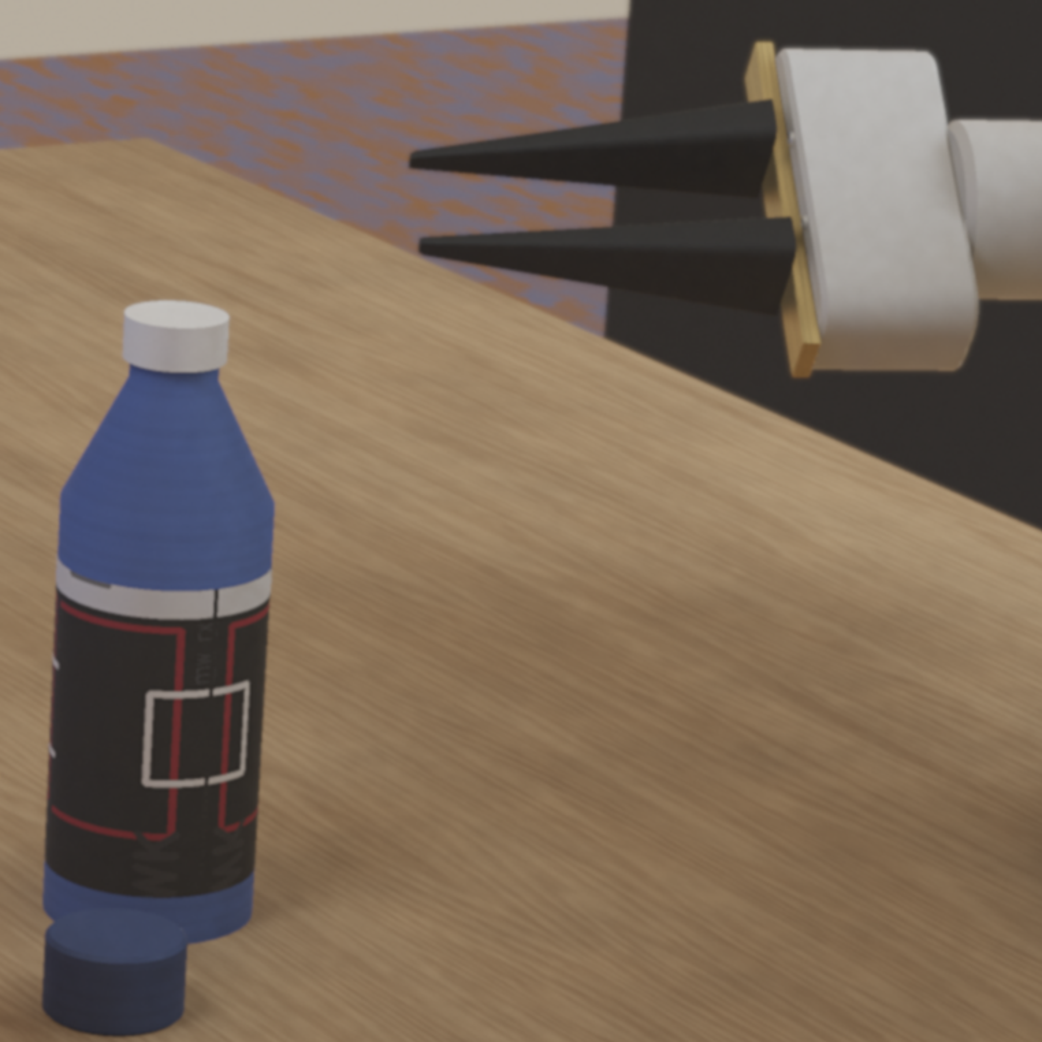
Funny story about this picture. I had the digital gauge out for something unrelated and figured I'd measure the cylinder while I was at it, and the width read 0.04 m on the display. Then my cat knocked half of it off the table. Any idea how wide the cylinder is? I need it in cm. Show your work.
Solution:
Actual size = 4.0 cm (given)
No estimate is needed, so the answer is 4.0 cm.
